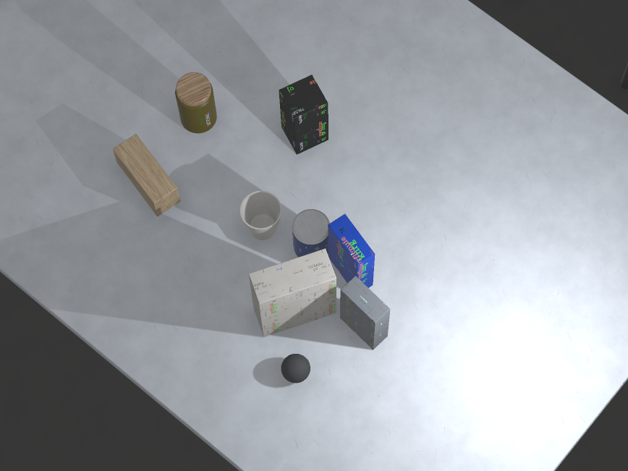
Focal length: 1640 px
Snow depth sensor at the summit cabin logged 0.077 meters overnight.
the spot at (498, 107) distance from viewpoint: 3.4 meters.
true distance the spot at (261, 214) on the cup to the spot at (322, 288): 0.3 meters.
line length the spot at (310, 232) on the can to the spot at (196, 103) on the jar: 0.3 meters.
